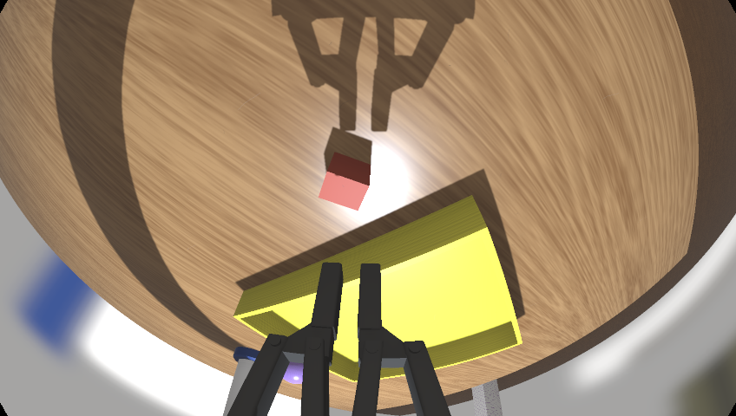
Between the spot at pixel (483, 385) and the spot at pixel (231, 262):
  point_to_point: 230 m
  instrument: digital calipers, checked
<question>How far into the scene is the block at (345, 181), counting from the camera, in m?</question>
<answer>0.148 m</answer>
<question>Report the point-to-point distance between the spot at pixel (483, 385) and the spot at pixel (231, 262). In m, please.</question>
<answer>I think there's been a mix-up: it looks like 2.774 m, not 230 m.</answer>
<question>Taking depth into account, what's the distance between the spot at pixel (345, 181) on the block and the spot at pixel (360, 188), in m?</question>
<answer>0.01 m</answer>
